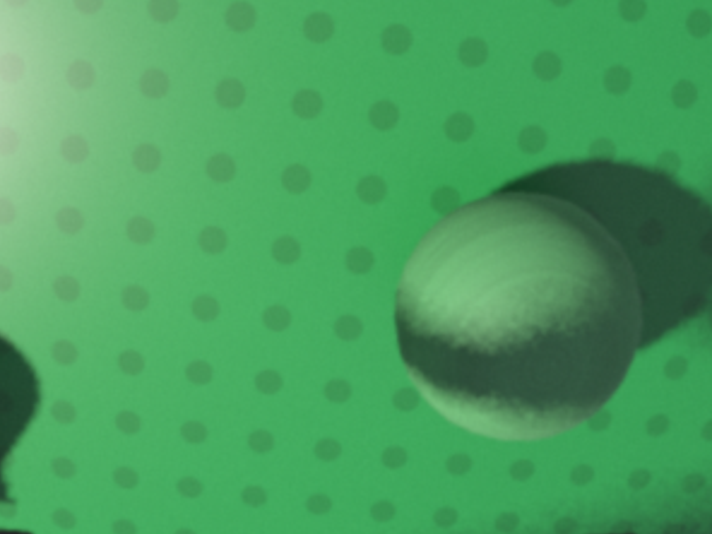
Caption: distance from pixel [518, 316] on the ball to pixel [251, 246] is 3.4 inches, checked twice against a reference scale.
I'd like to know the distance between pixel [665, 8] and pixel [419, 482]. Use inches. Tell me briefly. 6.3 inches
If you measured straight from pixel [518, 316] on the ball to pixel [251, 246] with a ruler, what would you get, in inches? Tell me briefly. 3.4 inches, as you mentioned.
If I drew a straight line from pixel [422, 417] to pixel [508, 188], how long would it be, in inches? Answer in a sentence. It comes to 2.9 inches.
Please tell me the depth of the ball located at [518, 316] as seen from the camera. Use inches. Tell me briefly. 7.4 inches.
